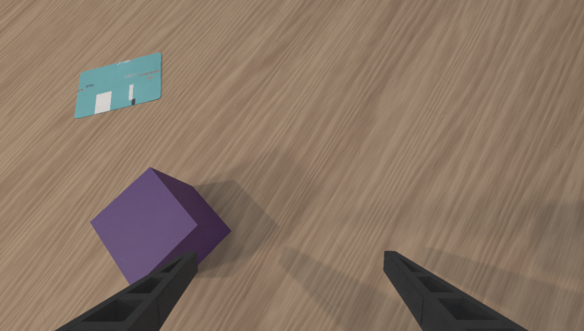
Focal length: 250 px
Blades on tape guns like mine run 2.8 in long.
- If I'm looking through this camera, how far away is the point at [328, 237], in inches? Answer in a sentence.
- Relative to the camera, the point at [328, 237] sits at a depth of 6.6 in.
